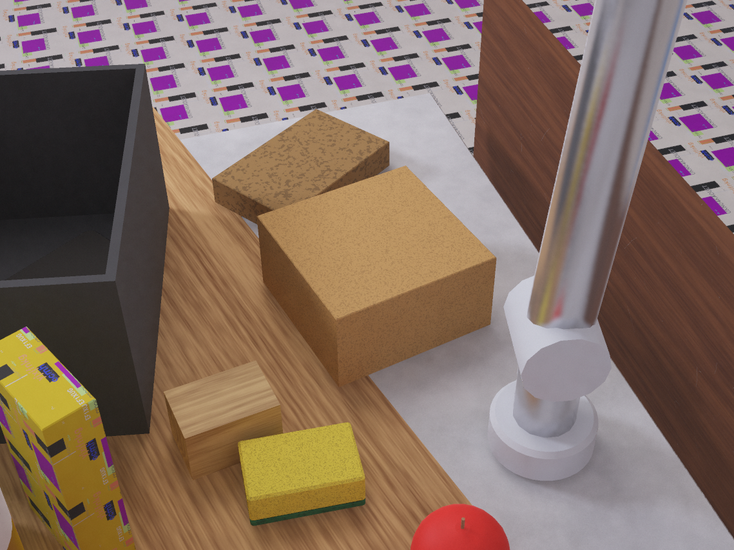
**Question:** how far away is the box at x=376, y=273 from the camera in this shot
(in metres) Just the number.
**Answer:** 0.915

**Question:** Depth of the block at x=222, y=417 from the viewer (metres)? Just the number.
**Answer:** 0.838

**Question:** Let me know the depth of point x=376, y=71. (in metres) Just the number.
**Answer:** 2.892

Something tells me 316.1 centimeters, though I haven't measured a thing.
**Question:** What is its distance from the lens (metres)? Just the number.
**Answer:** 2.892

